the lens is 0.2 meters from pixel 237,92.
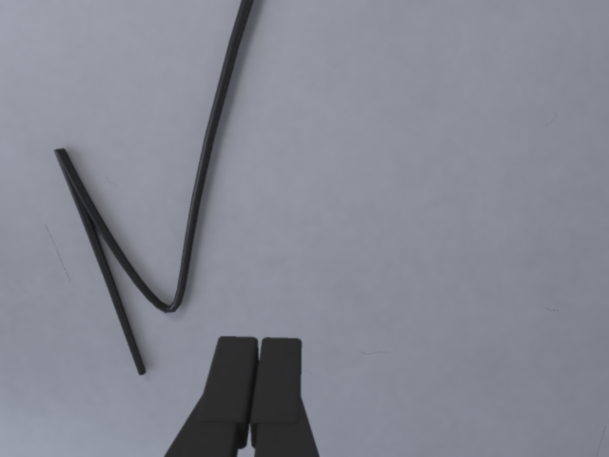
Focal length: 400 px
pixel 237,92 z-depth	0.2 meters
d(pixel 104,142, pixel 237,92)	0.078 meters
